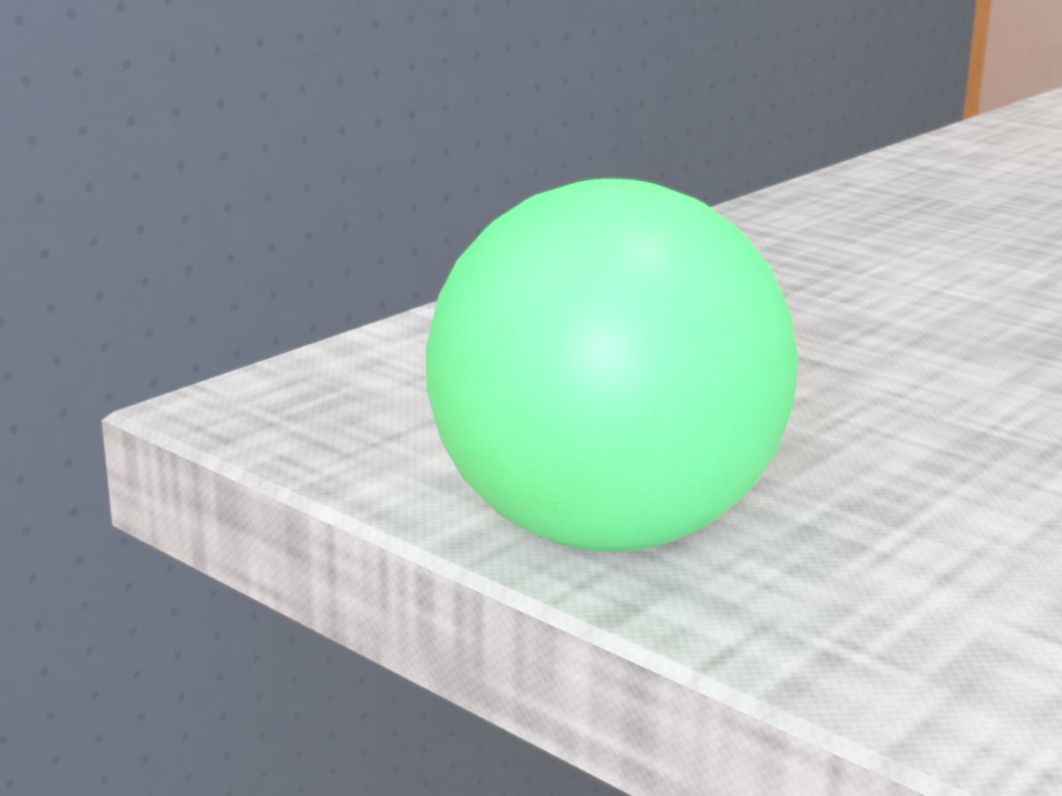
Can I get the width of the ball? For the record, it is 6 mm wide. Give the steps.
6 mm can't be right, so I'll go by the picture.
Distance ≈ 27.5 cm
Endpoints: (435, 424), (787, 307)
Apparent size = √((787 − 435)² + (424 − 307)²) = 371 px
Focal length ≈ 1590 px
Physical size = distance × apparent size / focal length = 27.5 × 371 / 1590 = 6.4 cm
